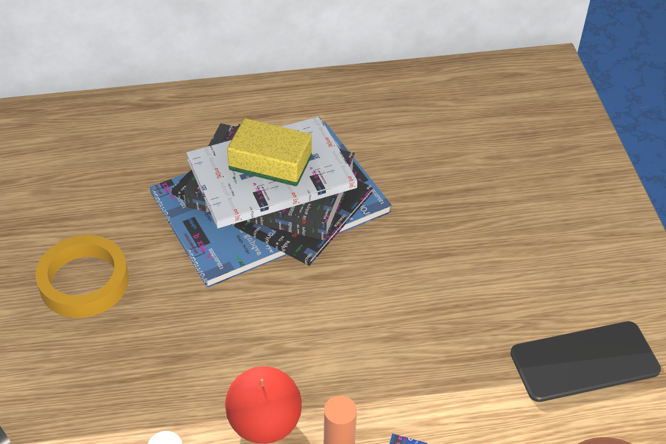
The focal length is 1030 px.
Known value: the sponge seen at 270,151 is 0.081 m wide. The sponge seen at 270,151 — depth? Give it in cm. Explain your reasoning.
Actual span = 8.1 cm (given)
Endpoints: (263, 178), (276, 125)
Apparent span = √((276 - 263)² + (178 - 125)²) = 55 px
Depth = focal length × actual span / apparent span = 1030 × 8.1 / 55 = 151.7 cm
